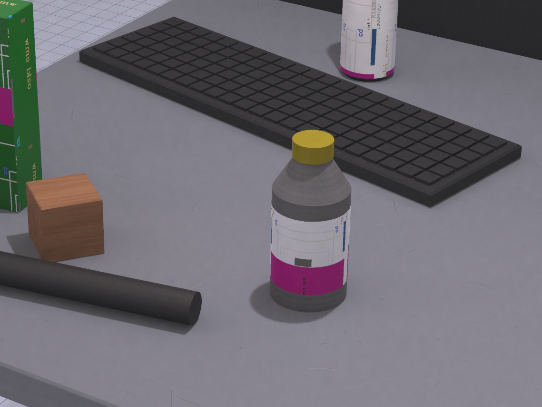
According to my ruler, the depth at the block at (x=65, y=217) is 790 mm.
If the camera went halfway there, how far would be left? 395 mm
